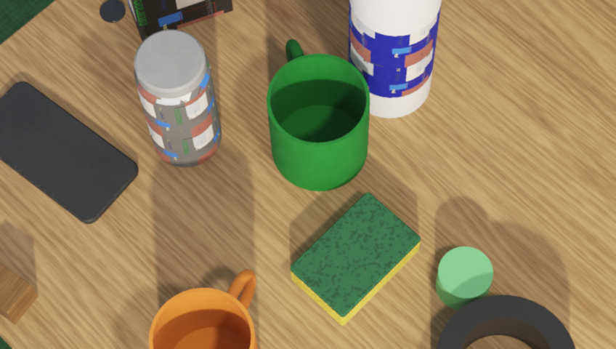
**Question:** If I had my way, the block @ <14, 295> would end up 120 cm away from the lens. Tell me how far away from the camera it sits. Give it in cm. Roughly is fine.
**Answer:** 117 cm

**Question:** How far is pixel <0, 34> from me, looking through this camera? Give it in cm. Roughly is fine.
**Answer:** 239 cm

